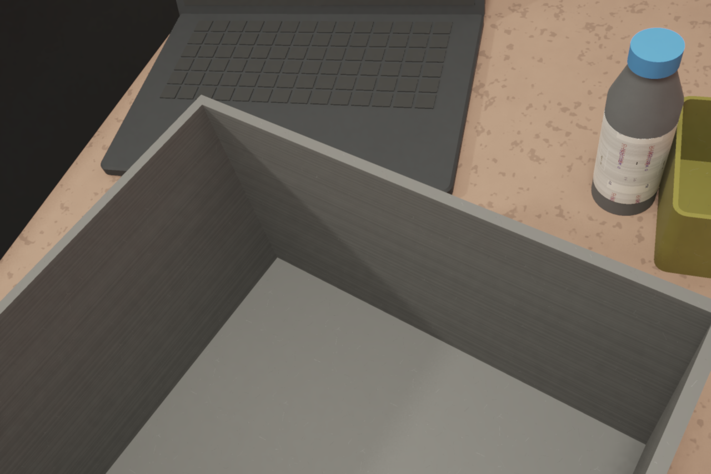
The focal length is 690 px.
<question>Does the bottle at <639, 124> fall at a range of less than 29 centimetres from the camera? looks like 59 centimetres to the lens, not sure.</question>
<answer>nope</answer>
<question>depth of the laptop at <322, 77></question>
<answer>63 centimetres</answer>
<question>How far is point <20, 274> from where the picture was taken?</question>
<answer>58 centimetres</answer>
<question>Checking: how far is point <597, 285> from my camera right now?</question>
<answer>31 centimetres</answer>
